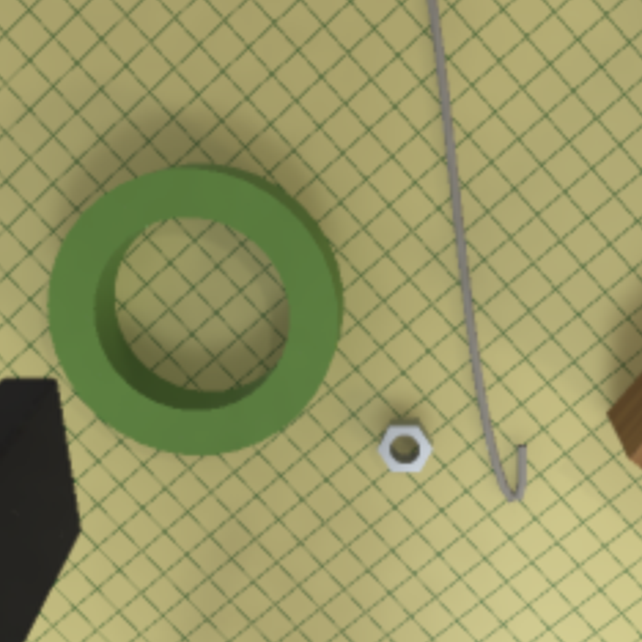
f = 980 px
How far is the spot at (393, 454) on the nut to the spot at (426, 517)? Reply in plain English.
The segment joining the spot at (393, 454) on the nut and the spot at (426, 517) has a length of 33 millimetres.
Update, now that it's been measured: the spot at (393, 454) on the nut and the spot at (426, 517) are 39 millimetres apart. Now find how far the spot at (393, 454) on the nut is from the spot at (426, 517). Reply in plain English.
Between the spot at (393, 454) on the nut and the spot at (426, 517), the distance is 39 millimetres.
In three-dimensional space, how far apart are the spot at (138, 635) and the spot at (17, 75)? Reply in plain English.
In the real scene, the spot at (138, 635) and the spot at (17, 75) are separated by 288 millimetres, point to point.
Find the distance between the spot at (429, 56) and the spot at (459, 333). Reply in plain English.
Straight-line distance, the spot at (429, 56) to the spot at (459, 333): 131 millimetres.
